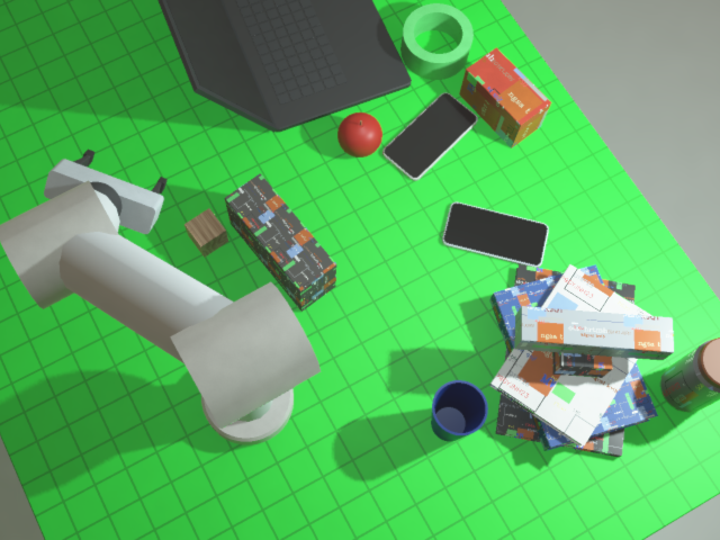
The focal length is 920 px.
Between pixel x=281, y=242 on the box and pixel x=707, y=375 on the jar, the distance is 22.4 inches.
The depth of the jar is 44.8 inches.
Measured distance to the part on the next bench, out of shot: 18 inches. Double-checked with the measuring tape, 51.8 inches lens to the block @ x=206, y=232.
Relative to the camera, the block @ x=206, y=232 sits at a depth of 51.8 inches.
